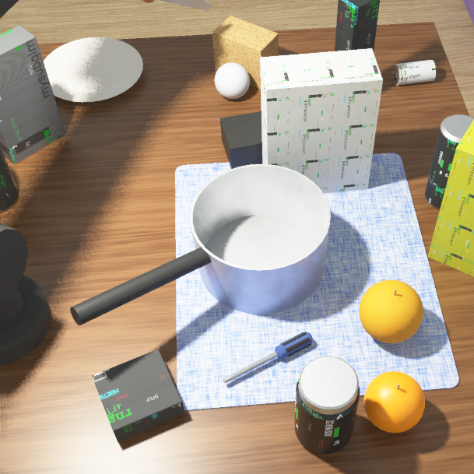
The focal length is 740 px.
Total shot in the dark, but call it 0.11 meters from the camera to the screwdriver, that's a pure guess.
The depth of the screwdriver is 0.872 meters.
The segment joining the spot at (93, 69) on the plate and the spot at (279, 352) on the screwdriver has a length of 0.616 meters.
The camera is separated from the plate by 1.193 meters.
